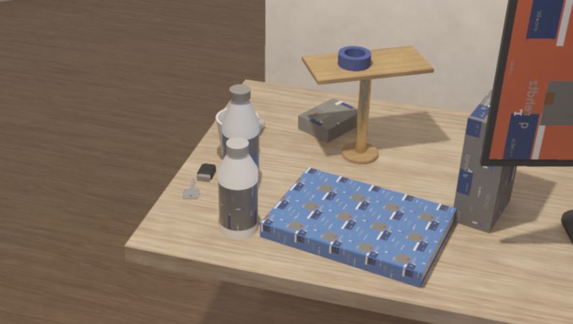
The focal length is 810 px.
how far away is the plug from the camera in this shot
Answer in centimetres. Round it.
124

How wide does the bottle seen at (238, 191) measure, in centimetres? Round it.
5

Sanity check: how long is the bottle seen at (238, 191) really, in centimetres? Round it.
15

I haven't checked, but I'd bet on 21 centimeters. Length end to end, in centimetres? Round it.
15

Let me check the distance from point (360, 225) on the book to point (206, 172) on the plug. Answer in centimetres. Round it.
27

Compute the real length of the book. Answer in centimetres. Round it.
24

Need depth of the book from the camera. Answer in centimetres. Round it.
111

